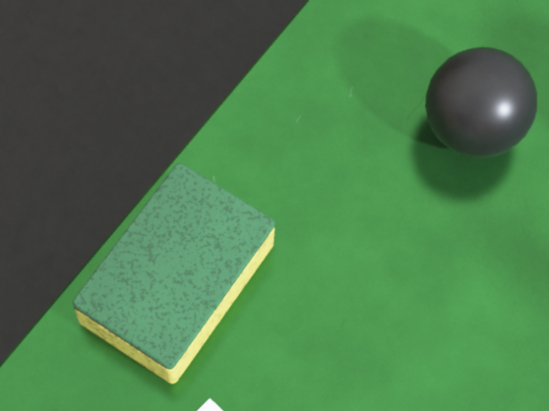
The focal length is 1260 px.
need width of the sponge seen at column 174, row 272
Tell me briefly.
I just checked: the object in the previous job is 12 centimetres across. Edge to edge, the sponge seen at column 174, row 272 spans 7.4 centimetres.
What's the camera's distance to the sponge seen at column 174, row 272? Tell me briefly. Along the camera's viewing axis, the sponge seen at column 174, row 272 is 71.6 centimetres out.
